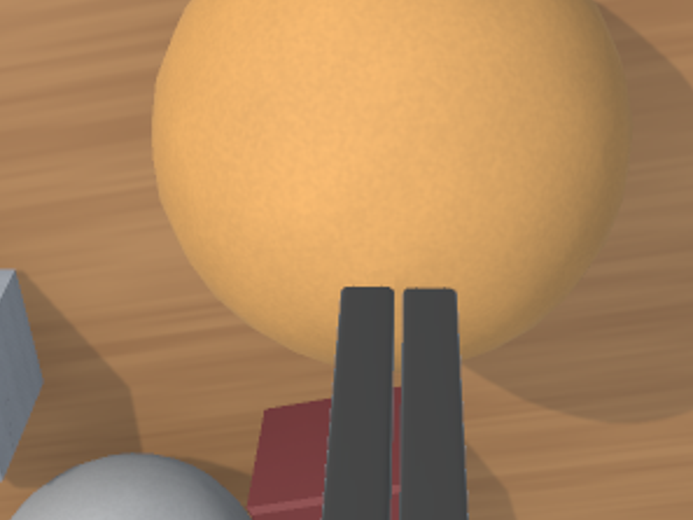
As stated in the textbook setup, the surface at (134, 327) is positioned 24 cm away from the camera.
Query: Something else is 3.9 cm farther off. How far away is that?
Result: 27.9 cm
